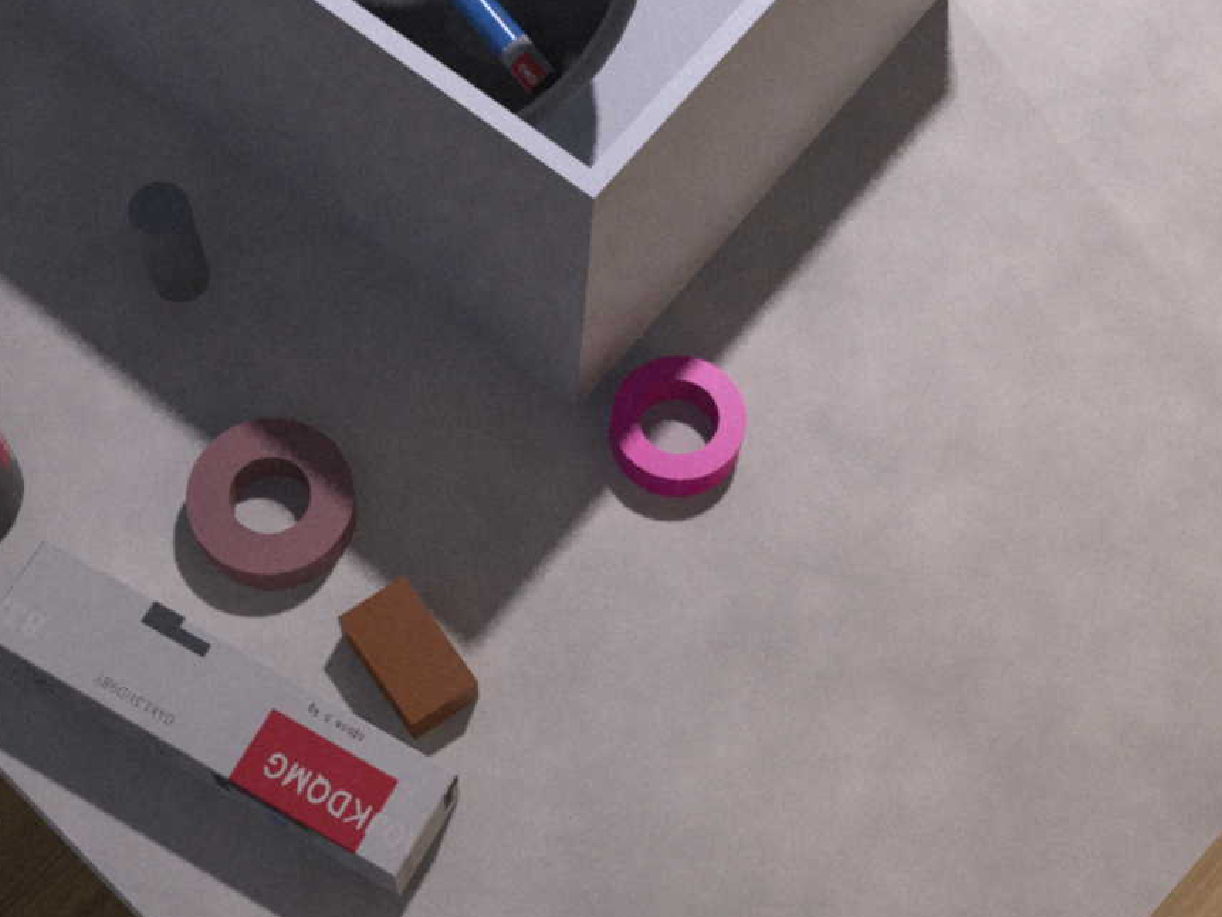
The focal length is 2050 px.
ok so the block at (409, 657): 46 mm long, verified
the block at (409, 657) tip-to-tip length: 46 mm.
